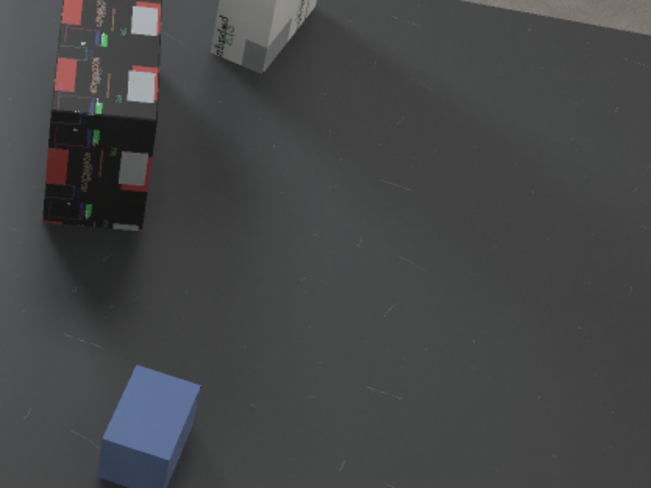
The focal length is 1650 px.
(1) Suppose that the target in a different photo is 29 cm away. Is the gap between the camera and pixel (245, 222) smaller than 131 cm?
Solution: yes
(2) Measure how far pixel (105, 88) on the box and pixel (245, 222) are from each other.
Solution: Around 13 cm.
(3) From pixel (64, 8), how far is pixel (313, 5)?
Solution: 24 cm
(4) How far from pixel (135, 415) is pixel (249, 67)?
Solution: About 33 cm.
